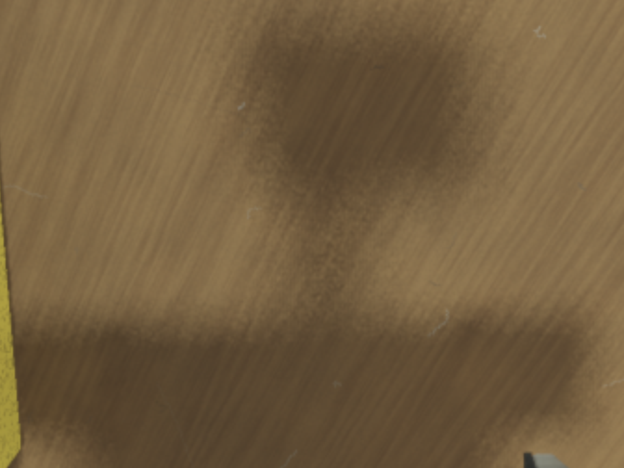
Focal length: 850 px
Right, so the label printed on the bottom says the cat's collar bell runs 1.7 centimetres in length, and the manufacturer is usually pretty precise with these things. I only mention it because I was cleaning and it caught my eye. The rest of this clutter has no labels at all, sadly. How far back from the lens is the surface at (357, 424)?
Around 21 centimetres
